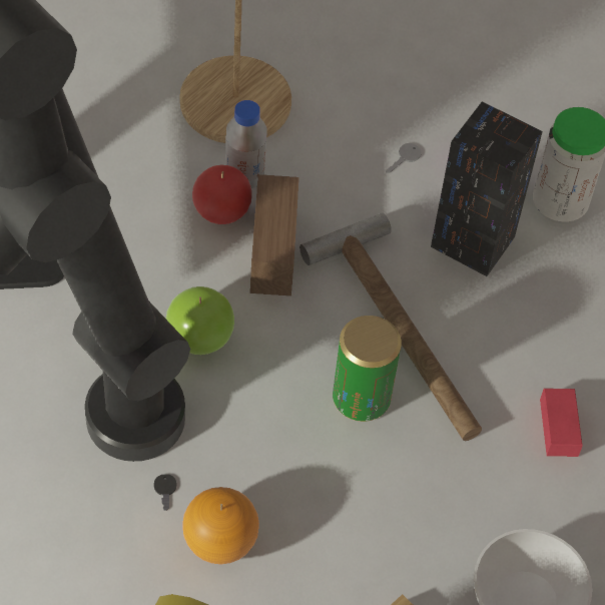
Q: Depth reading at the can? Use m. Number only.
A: 1.75
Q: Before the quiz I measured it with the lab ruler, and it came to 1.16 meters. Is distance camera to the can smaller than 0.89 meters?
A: no
